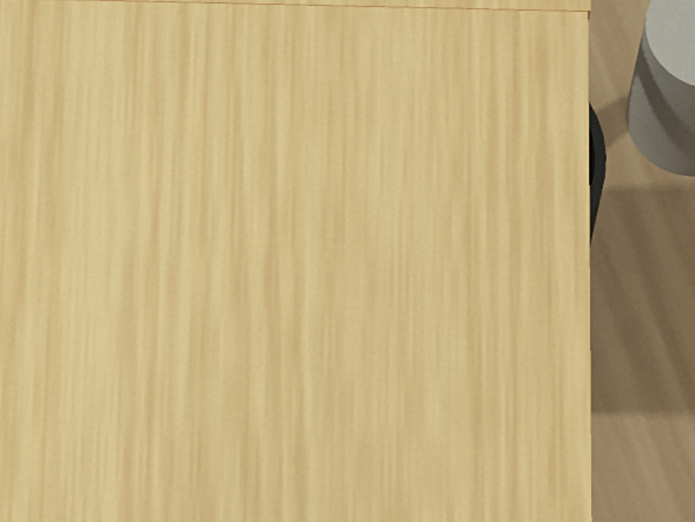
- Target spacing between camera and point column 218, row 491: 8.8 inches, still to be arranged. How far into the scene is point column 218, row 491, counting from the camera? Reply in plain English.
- About 31.4 inches from the camera.
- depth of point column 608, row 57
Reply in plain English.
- It's roughly 51 inches from the lens.
